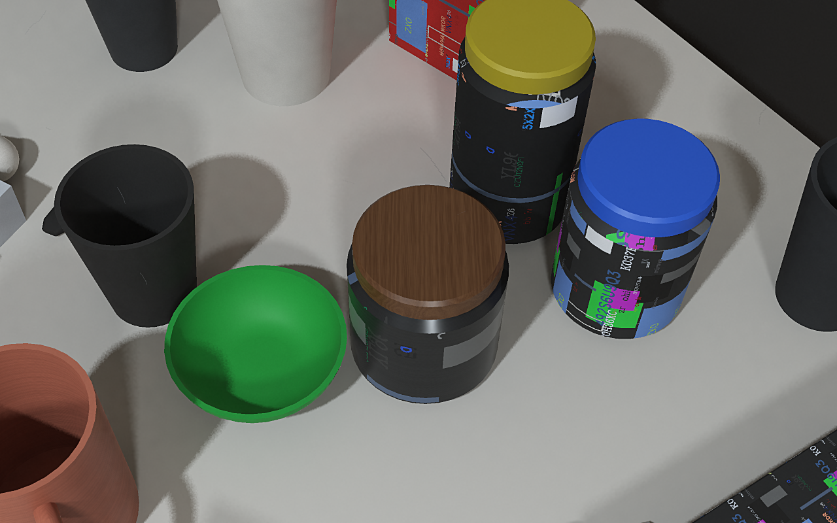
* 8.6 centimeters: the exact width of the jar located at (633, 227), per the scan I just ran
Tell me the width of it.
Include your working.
Actual size: about 8.6 cm (from the question)
So the width is 8.6 cm.
